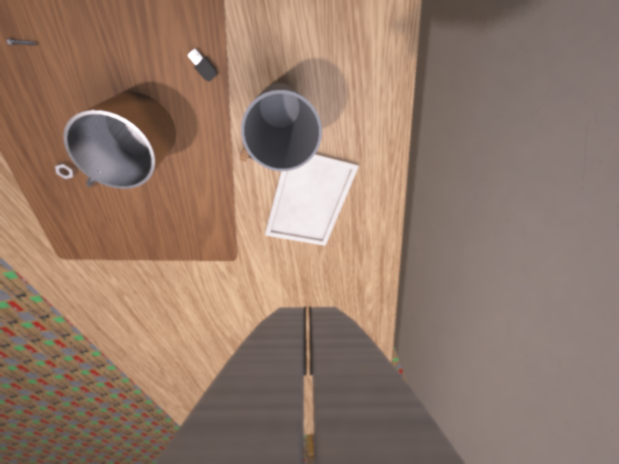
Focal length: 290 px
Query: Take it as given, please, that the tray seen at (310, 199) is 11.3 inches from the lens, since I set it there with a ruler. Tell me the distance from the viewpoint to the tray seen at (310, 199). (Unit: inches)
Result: 11.3 inches
